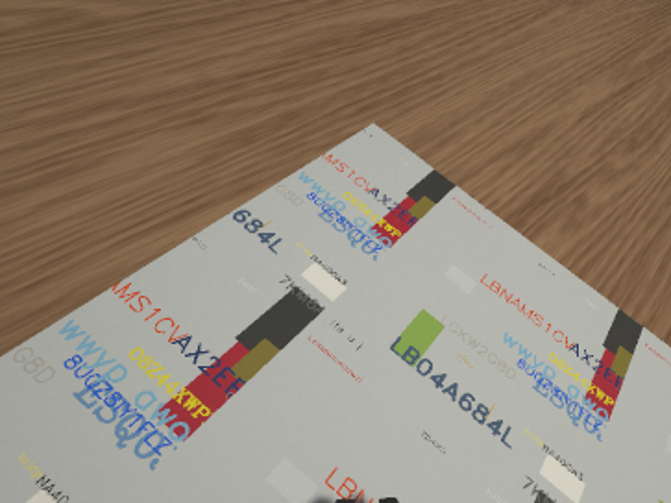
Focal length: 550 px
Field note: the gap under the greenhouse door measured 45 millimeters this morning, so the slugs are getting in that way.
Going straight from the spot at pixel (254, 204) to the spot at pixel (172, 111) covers 58 millimeters.
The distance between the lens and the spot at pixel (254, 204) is 223 millimeters.
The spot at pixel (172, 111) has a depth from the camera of 243 millimeters.
